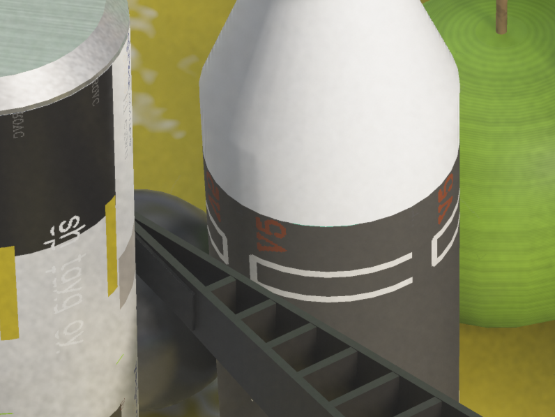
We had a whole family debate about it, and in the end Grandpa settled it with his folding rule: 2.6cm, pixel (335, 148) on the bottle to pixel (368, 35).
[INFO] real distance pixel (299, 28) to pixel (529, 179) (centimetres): 10.8
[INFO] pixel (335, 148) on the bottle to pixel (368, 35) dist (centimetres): 2.6
